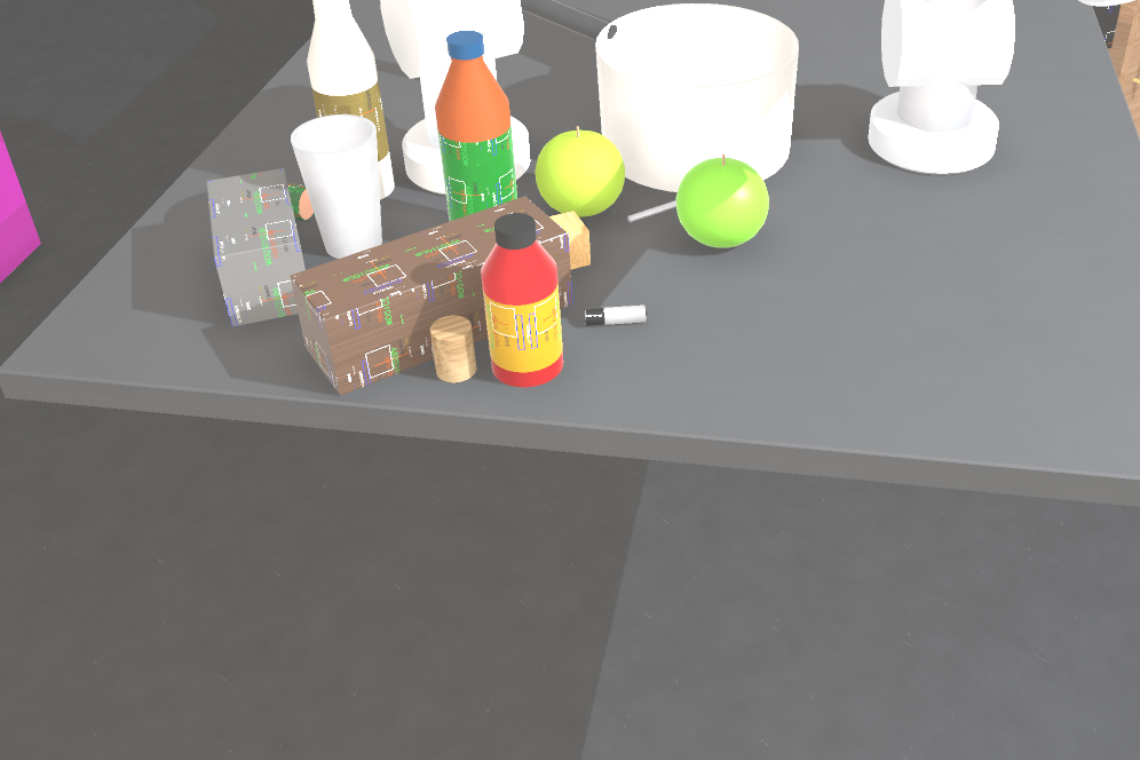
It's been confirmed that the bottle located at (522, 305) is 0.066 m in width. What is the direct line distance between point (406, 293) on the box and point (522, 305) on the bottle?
0.116 m
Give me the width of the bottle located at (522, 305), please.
0.066 m
